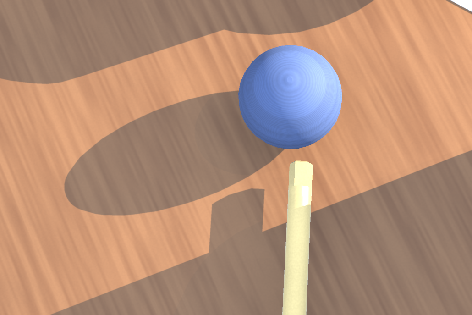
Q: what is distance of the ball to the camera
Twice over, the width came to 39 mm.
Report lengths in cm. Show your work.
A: Physical span: about 3.9 cm, as given
Endpoints: (247, 68), (333, 125)
Span in pixels = sqrt((333 - 247)^2 + (125 - 68)^2) = 103 px
Focal length: about 1260 px
Distance from the camera = focal length * physical span / span in pixels = 1260 * 3.9 / 103 = 47.7 cm
